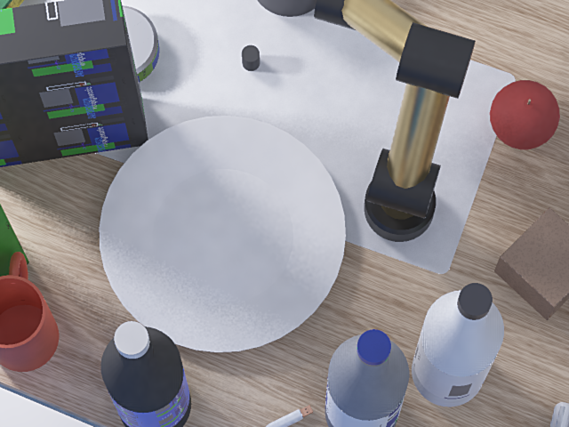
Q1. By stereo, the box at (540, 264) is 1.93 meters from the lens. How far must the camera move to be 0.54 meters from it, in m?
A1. 1.39 meters

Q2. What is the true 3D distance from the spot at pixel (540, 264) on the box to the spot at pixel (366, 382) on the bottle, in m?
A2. 0.3 meters

